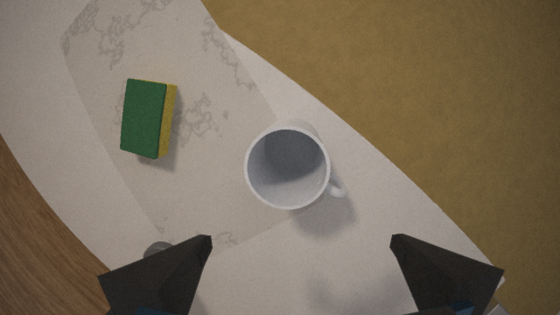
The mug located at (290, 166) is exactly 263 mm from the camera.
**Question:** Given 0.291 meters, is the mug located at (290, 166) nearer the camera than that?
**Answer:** yes

